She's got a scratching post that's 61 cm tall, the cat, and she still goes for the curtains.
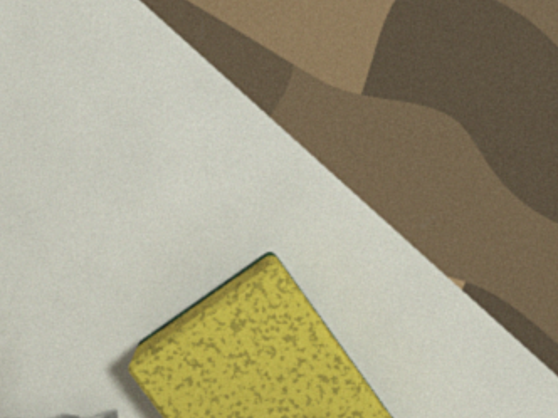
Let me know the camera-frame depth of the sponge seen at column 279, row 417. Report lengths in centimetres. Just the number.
21.7
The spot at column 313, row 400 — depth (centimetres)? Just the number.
21.7
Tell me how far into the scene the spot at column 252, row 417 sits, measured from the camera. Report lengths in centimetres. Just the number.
21.6
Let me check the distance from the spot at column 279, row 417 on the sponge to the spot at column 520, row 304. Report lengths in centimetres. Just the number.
9.9
